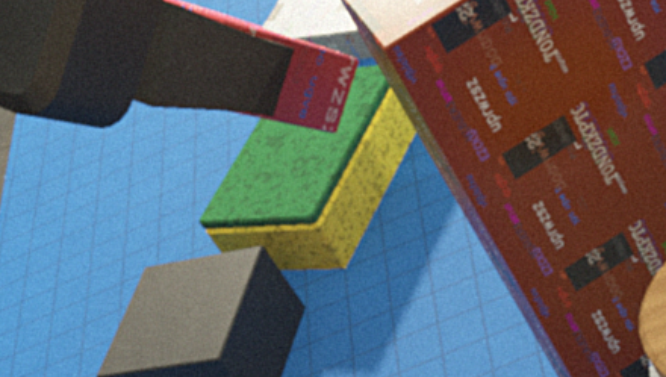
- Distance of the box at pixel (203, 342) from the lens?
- Around 0.707 metres.
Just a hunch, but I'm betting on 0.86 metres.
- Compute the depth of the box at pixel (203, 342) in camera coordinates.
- Somewhere near 0.707 metres.
